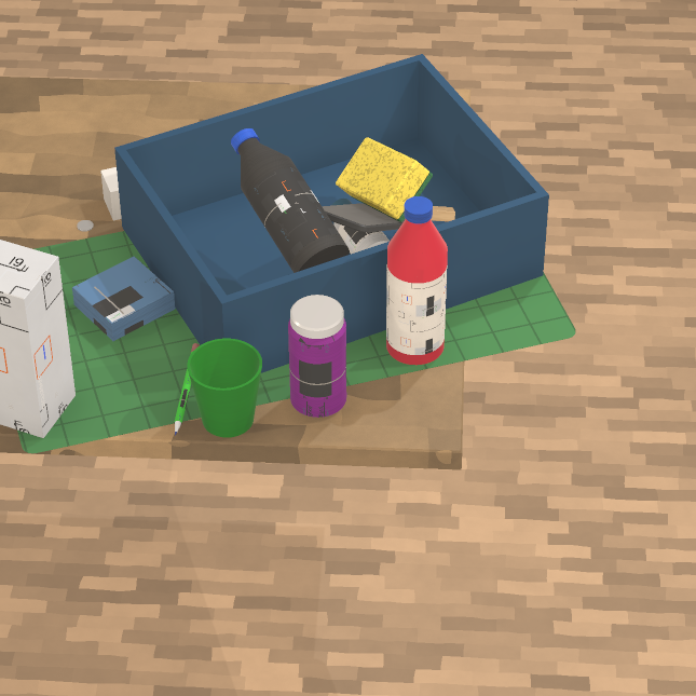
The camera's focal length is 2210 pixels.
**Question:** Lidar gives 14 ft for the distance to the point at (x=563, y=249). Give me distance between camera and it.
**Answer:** 14 ft

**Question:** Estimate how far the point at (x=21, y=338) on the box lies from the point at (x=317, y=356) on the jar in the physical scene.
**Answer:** 1.1 ft

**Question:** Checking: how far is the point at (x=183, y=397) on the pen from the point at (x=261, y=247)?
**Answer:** 1 ft

